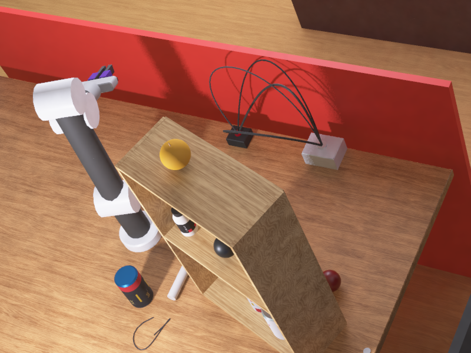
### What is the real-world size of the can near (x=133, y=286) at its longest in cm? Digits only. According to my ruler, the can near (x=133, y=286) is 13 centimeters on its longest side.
13

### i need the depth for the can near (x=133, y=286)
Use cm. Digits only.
275

